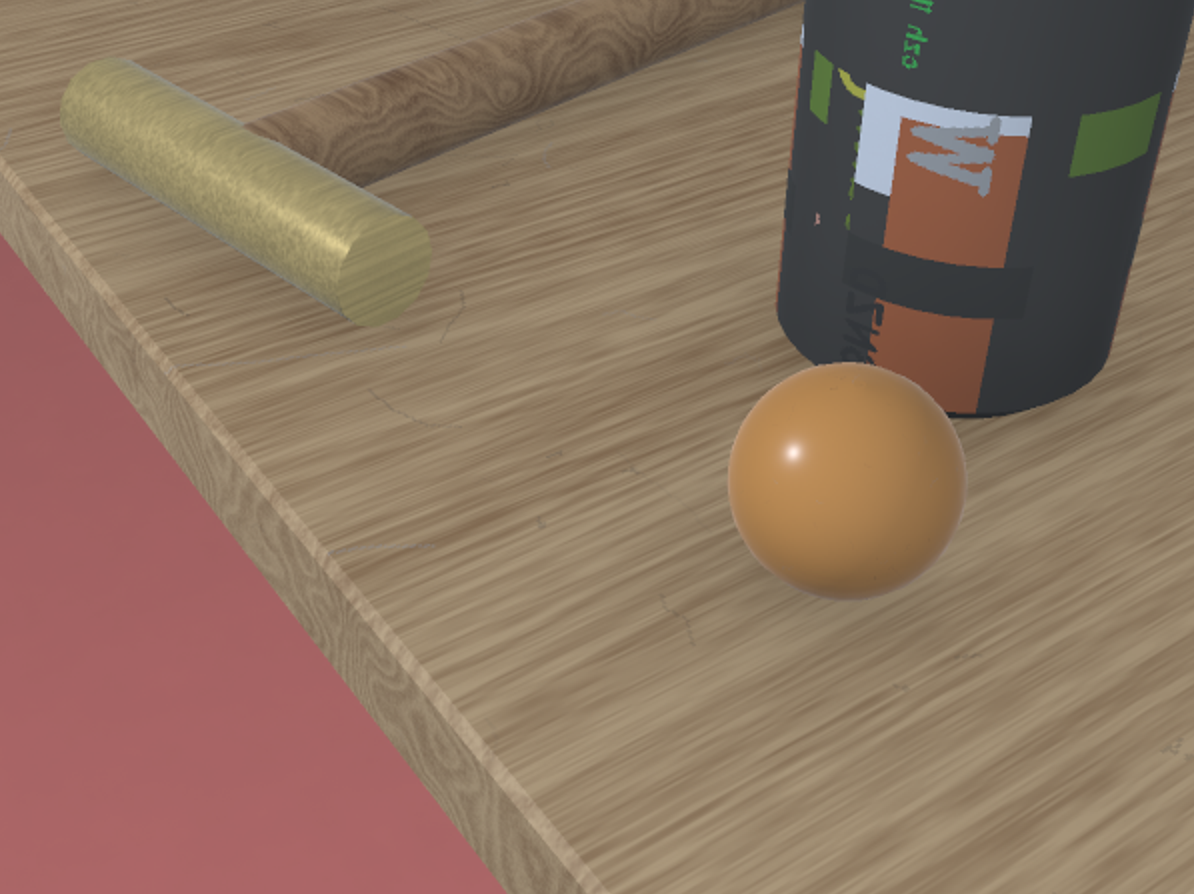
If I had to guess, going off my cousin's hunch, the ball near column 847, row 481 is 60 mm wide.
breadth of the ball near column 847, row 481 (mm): 41
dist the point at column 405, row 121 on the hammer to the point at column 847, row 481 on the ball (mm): 184
